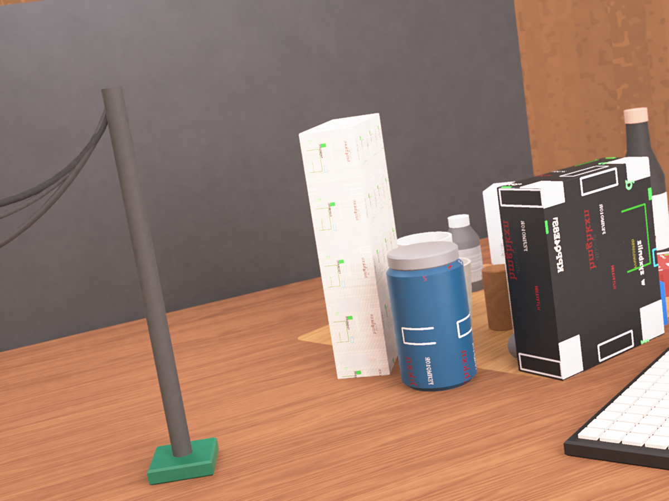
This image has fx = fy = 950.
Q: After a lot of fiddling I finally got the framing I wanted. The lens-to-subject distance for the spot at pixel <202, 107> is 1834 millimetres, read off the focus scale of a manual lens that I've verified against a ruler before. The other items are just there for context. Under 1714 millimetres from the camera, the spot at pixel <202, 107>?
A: no
